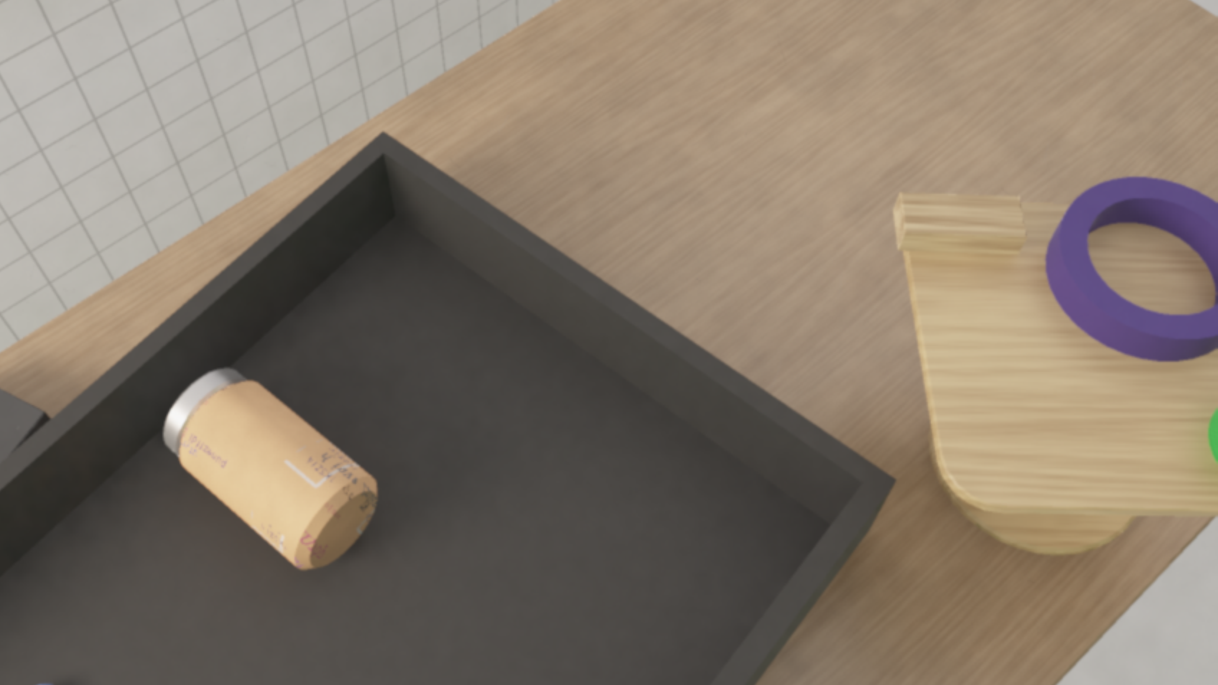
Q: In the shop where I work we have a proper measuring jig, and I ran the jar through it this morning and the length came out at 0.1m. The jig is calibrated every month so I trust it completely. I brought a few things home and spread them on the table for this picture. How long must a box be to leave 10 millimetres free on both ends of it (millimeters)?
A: Going by the figure you gave, it's 120 millimetres.
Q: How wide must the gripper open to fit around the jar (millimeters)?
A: 48 millimetres
